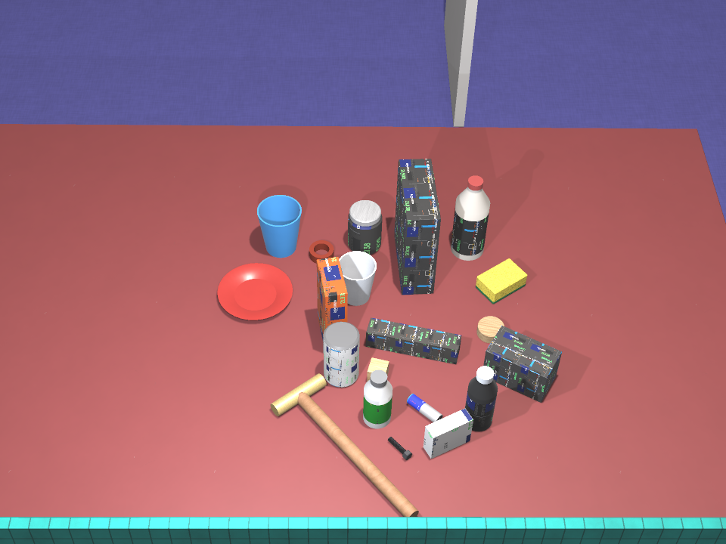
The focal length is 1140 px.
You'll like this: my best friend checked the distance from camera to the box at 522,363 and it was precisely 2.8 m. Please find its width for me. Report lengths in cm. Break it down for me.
Distance from the camera = 280.0 cm, as given
Endpoints: (487, 348), (554, 378)
Apparent size = sqrt((554 - 487)^2 + (378 - 348)^2) = 73 px
Real size = distance from the camera * apparent size / focal length = 280.0 * 73 / 1140 = 17.9 cm
